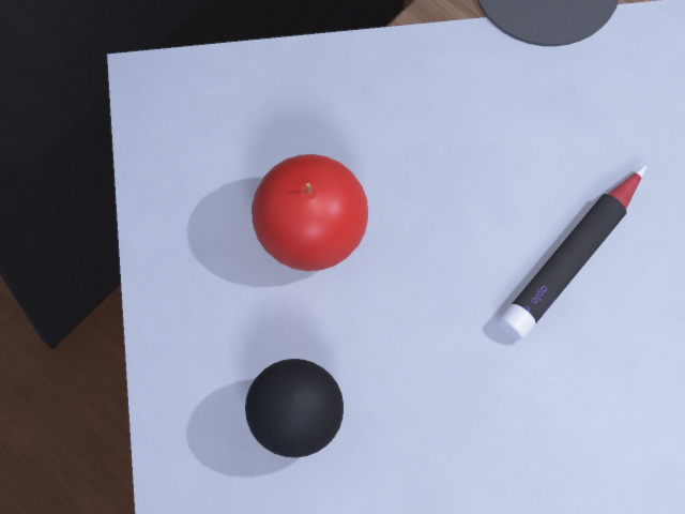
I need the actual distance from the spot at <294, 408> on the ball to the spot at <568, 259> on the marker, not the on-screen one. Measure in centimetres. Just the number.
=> 19.6
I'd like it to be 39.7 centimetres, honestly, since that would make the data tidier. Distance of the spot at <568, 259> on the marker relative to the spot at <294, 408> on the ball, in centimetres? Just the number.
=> 19.6
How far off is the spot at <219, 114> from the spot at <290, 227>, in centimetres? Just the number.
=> 12.6
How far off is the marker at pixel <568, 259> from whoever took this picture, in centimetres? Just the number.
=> 90.1
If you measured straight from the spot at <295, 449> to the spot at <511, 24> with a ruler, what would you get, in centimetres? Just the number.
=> 32.2
